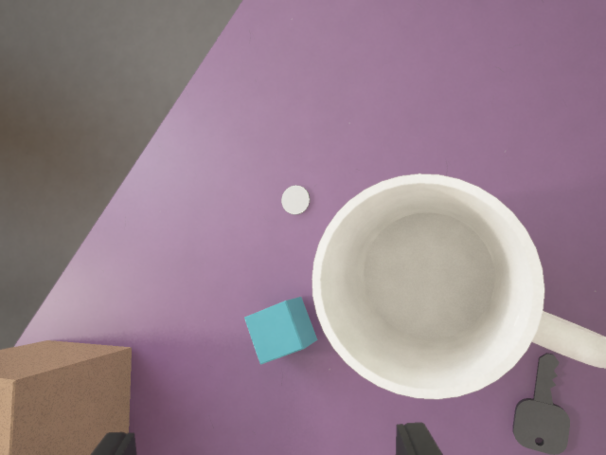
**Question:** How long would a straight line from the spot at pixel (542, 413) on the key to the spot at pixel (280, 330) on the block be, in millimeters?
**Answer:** 136

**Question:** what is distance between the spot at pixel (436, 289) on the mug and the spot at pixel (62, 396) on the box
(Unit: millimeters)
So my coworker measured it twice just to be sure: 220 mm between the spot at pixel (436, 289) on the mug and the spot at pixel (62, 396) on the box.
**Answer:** 220

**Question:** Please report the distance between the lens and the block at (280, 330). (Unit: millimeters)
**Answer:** 225

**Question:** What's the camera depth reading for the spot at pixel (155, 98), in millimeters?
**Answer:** 1320

